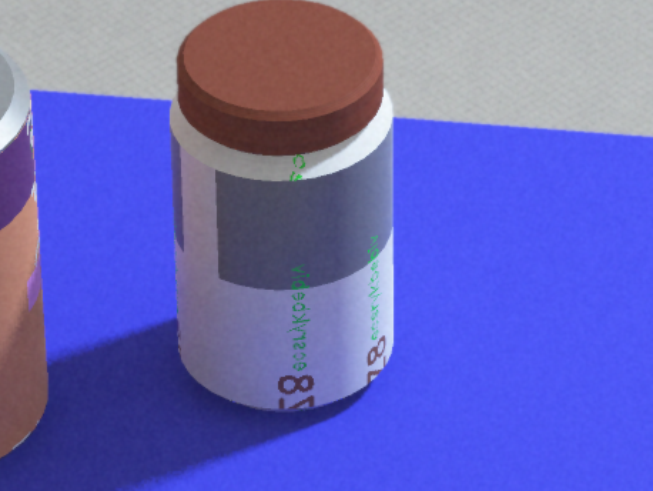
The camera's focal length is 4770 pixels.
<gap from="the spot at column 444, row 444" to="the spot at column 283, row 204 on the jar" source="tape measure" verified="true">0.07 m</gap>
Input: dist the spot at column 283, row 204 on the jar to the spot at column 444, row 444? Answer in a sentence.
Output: I get 0.07 m.
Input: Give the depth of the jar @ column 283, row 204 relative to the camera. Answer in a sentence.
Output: That's 1 m.
